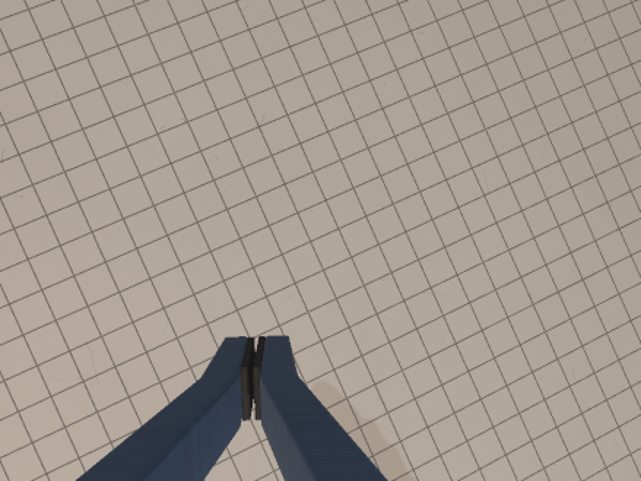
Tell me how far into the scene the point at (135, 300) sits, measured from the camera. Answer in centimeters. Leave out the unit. 22
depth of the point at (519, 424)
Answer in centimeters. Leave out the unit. 24.3
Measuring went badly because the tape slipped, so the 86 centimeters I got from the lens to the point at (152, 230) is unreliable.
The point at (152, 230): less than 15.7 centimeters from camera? no
